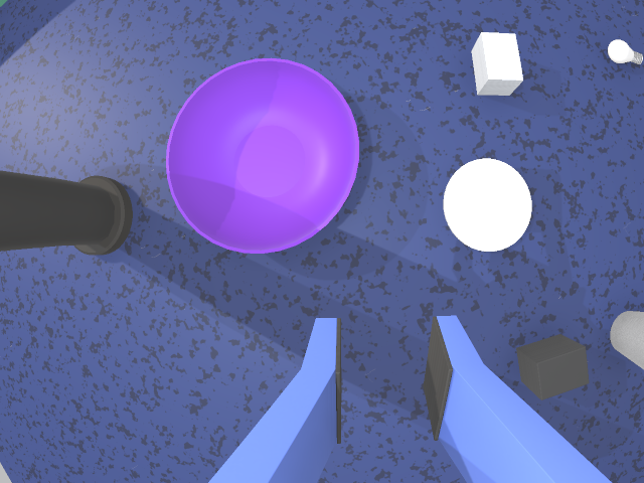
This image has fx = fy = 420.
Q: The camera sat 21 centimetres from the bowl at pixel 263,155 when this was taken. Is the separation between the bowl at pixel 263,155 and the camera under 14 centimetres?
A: nope
